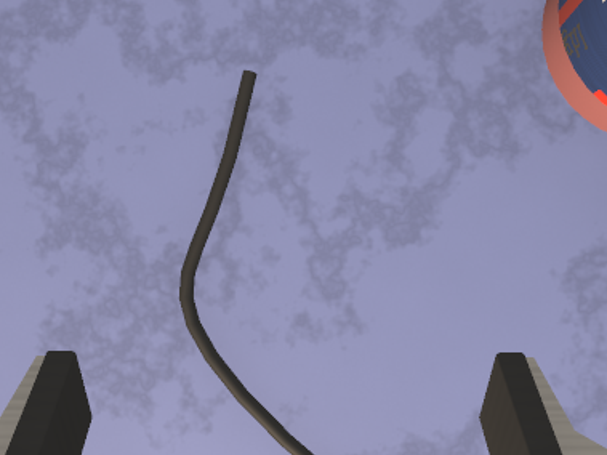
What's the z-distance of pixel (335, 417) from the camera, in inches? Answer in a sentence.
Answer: The z-distance from the camera to pixel (335, 417) is 7.1 inches.
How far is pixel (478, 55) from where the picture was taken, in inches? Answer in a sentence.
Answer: Seen from the camera, pixel (478, 55) lies at a depth of 7.3 inches.
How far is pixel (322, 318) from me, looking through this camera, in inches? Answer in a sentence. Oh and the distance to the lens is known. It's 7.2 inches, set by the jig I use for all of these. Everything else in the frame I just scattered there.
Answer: Measured from the camera, pixel (322, 318) is 7.2 inches away.
